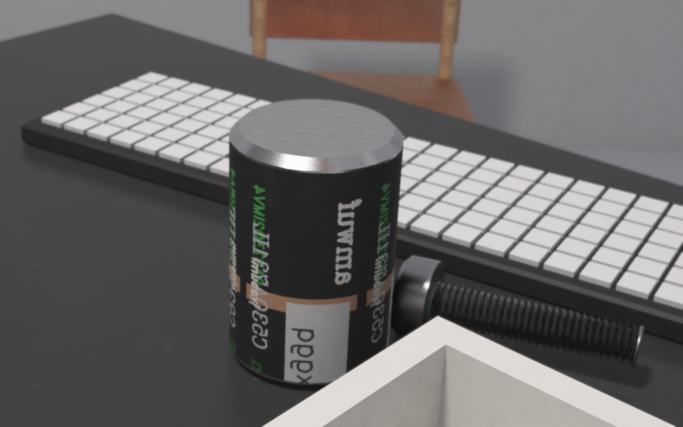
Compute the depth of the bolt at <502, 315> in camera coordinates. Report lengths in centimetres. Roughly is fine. 50 centimetres
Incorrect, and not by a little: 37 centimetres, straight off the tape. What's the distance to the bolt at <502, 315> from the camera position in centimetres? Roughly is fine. 37 centimetres
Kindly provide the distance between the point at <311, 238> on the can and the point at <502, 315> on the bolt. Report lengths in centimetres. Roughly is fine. 8 centimetres
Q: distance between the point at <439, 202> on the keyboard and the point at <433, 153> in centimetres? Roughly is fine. 5 centimetres
